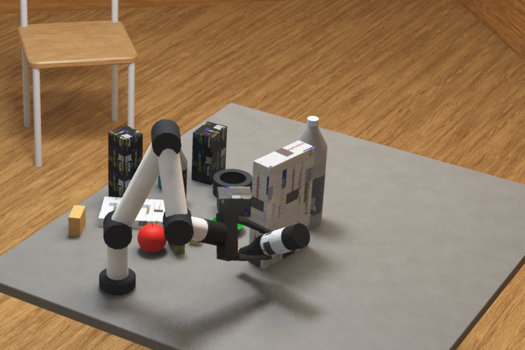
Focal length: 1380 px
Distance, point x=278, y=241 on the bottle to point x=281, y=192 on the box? 0.6 feet.
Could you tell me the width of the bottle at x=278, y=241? 0.2 feet.
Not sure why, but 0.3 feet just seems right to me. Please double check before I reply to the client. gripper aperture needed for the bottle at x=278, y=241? 0.2 feet.
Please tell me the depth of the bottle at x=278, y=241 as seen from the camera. 11.1 feet.
